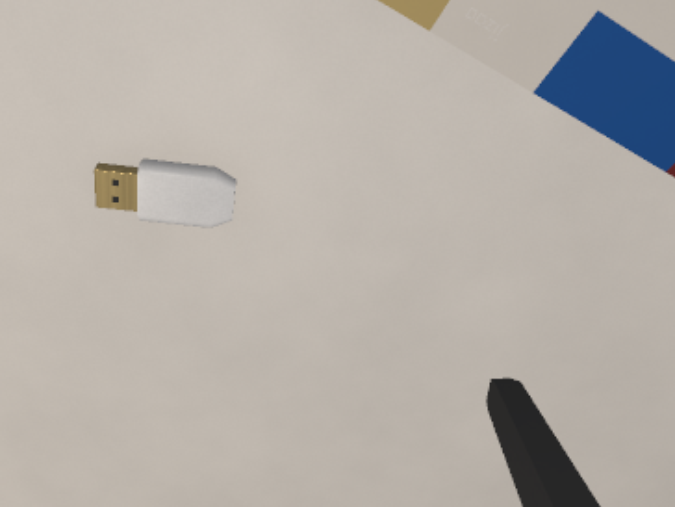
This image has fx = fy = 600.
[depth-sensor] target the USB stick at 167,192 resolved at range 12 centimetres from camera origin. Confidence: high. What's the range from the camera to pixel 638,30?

About 11.6 centimetres.

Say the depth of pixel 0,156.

About 11.8 centimetres.

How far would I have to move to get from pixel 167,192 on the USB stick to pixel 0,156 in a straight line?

About 3.6 centimetres.

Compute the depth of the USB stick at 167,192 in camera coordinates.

12 centimetres.

